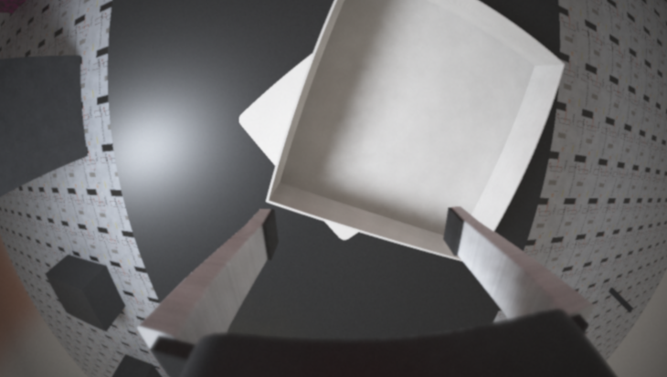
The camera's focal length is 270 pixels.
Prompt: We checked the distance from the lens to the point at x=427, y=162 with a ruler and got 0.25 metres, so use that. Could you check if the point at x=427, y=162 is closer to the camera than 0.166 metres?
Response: Nope

